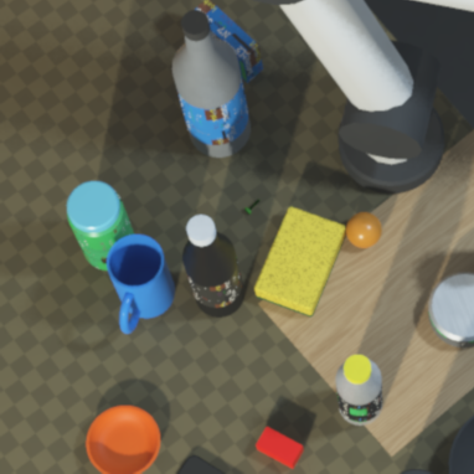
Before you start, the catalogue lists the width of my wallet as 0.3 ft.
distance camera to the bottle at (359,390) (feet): 7.1
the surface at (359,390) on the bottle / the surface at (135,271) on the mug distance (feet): 1.1
